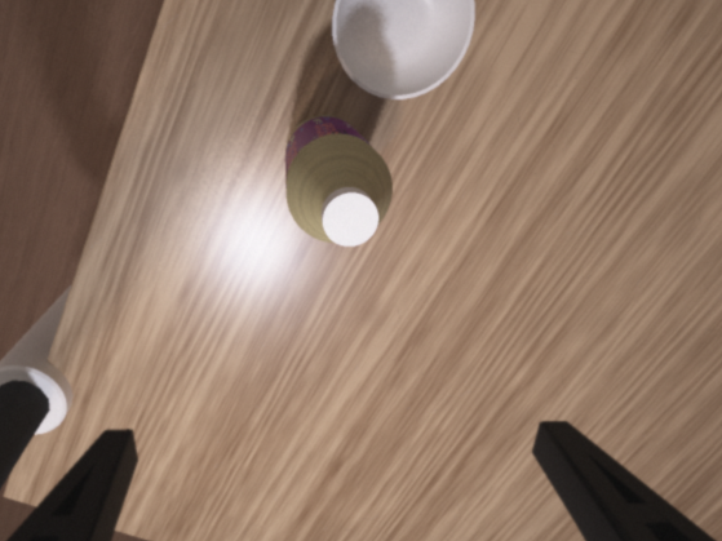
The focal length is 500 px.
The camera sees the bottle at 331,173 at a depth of 29.6 cm.
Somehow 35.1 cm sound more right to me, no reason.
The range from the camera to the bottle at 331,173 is 29.6 cm.
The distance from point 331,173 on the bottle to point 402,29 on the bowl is 19.2 cm.
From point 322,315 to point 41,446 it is 36.2 cm.
